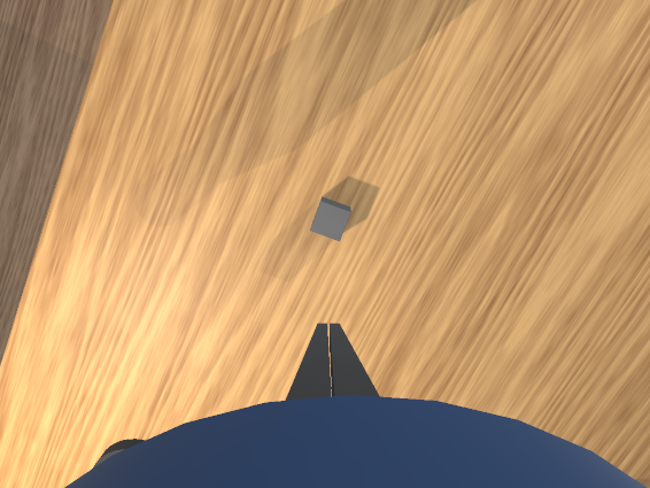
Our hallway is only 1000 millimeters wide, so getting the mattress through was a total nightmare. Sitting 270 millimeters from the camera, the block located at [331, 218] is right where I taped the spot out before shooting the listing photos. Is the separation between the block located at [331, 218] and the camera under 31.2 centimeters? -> yep
